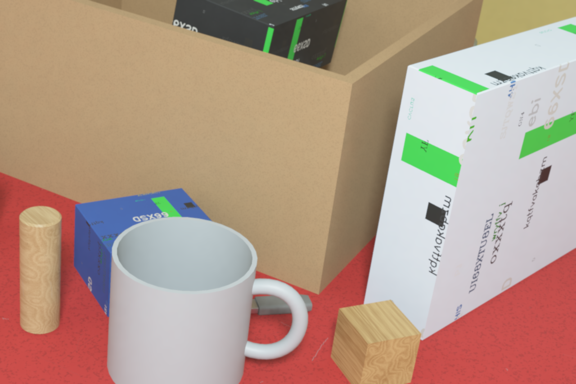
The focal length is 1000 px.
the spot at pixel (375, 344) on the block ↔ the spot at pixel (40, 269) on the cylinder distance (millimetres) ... 220
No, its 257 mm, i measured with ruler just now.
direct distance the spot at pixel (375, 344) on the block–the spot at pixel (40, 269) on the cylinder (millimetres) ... 257
